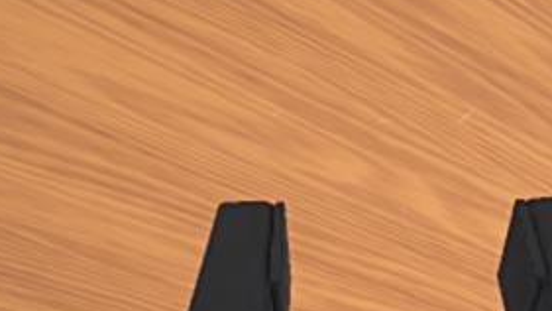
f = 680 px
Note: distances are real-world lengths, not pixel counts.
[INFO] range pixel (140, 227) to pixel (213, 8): 97 millimetres
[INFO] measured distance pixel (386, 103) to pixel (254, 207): 110 millimetres
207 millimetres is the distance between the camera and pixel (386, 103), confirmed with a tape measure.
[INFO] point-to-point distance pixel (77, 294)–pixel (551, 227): 224 millimetres
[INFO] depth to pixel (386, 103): 207 millimetres
